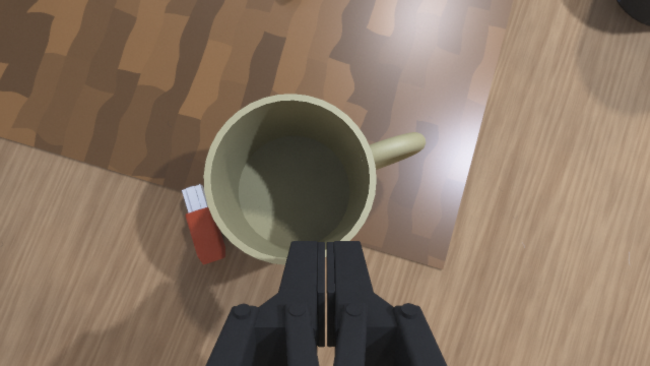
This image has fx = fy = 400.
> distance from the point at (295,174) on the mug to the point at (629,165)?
22.9 centimetres
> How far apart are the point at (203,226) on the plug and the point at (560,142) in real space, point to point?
24.2 centimetres
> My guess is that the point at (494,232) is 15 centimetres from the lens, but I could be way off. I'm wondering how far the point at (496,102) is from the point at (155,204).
23.6 centimetres
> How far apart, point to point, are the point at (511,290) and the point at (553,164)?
9 centimetres
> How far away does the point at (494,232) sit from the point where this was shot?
26.9 centimetres
